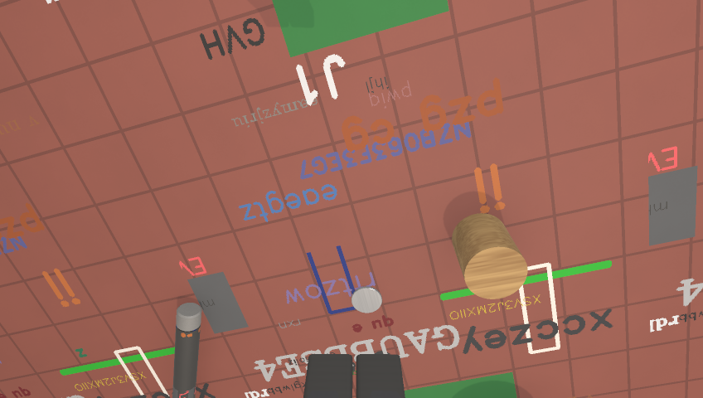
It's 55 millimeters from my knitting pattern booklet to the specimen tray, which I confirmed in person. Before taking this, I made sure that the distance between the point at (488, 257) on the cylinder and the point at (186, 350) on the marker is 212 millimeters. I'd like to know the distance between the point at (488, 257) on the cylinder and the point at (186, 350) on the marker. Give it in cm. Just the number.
21.2

